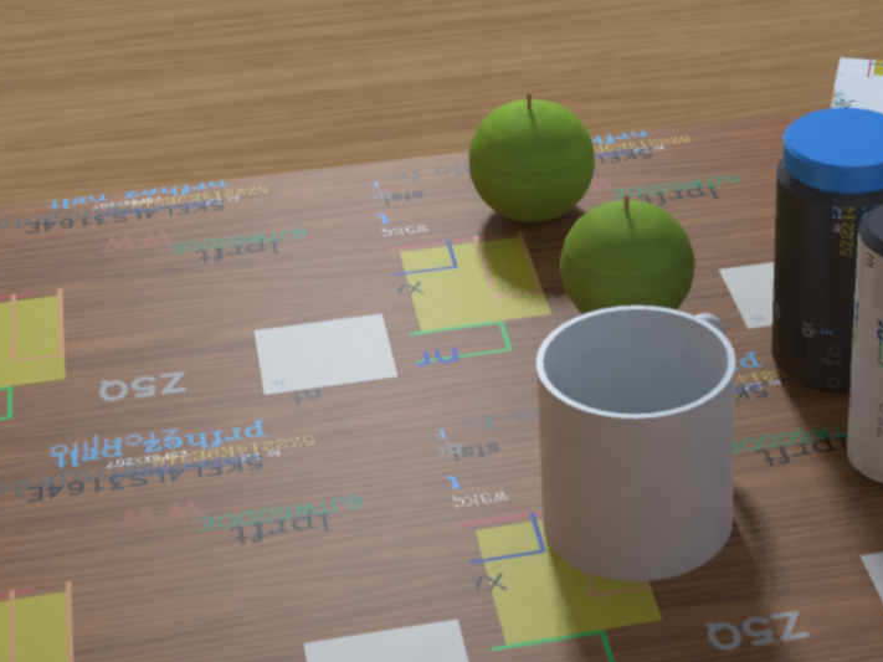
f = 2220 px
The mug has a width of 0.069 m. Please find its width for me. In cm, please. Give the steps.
True size = 6.9 cm (as stated)
There's nothing to calculate: the width is 6.9 cm.
